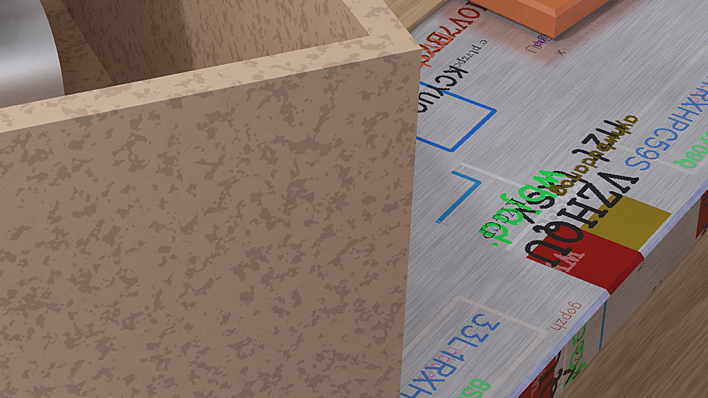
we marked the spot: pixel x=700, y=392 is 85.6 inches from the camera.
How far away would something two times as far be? It works out to 171.2 inches.
